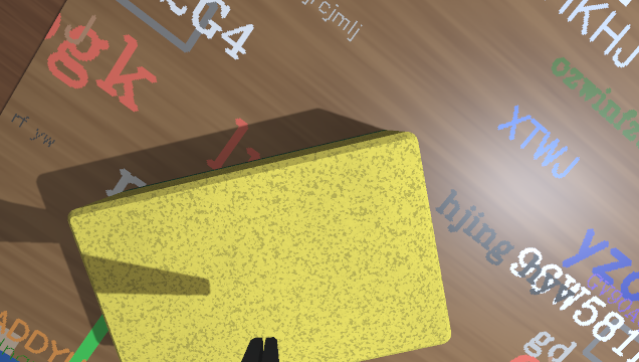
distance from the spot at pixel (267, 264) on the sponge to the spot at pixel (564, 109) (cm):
13.1
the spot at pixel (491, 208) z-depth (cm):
16
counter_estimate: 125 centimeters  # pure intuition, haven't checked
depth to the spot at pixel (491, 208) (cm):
16
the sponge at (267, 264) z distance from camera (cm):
12.1
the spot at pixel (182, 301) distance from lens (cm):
12.2
